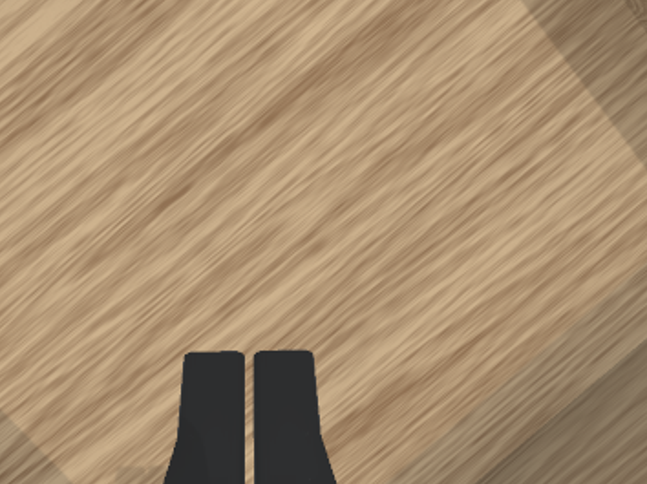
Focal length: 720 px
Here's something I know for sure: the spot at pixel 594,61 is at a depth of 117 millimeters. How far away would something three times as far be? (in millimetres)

351 millimeters.

